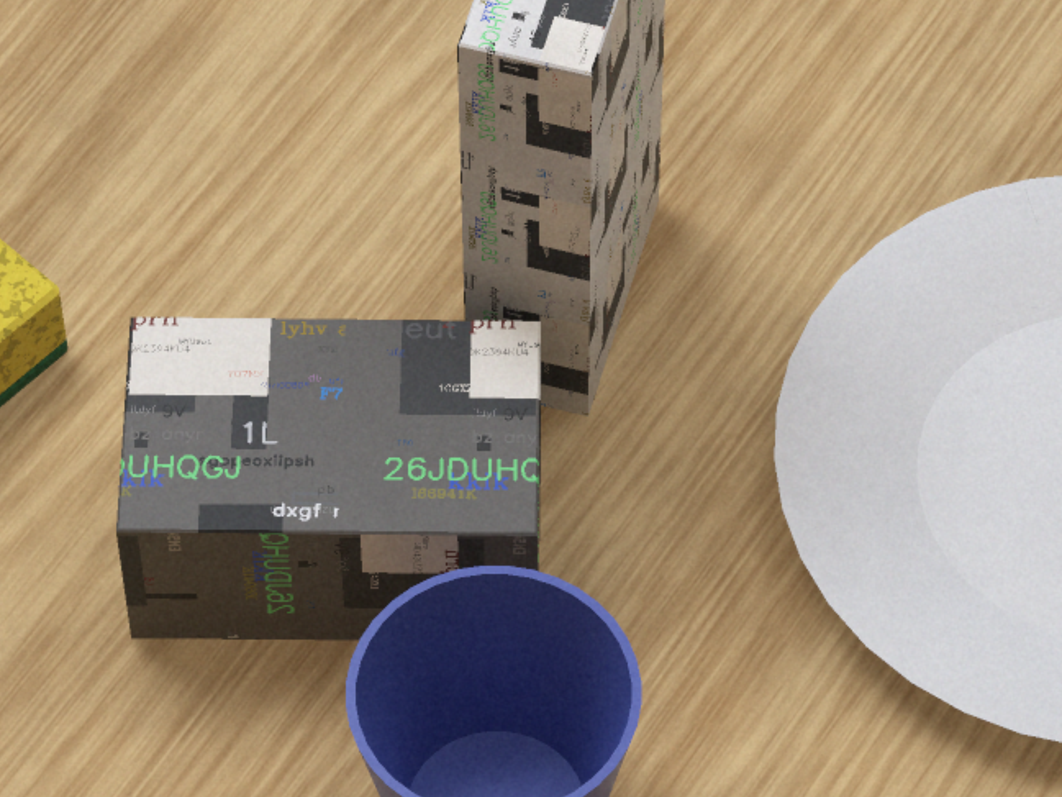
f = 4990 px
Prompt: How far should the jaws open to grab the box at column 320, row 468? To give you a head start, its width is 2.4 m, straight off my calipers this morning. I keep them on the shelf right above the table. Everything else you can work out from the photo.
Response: Roughly 0.13 m. The 2.4 m figure must have the wrong number or unit.

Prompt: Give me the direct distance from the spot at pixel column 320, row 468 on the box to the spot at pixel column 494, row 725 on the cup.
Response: 0.1 m.

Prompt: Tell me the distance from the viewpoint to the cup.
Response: 1.58 m.

